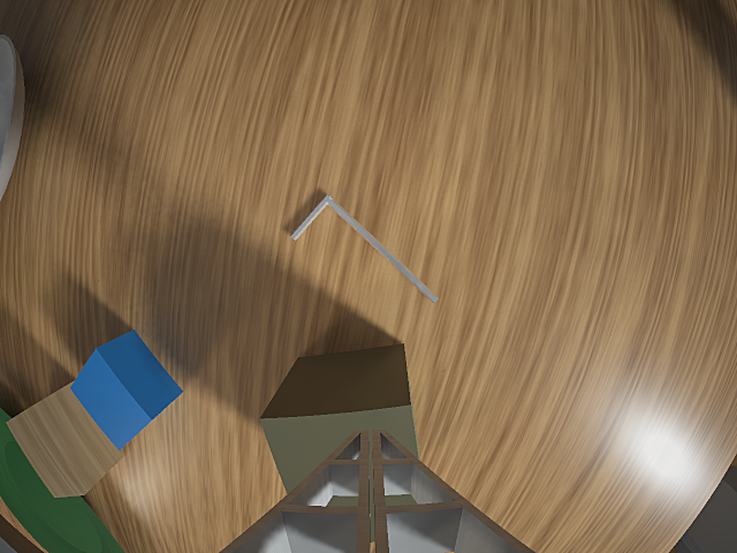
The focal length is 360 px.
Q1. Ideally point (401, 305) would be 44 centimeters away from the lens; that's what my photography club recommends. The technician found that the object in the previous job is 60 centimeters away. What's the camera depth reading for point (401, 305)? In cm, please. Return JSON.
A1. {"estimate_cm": 15.5}

